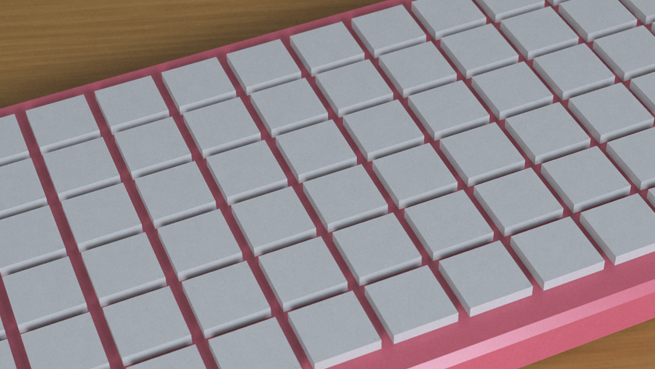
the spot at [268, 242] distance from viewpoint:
309 mm
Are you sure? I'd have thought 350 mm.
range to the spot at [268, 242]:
309 mm
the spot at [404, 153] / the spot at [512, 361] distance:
63 mm
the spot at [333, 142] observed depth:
334 mm
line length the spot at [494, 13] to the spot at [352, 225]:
93 mm
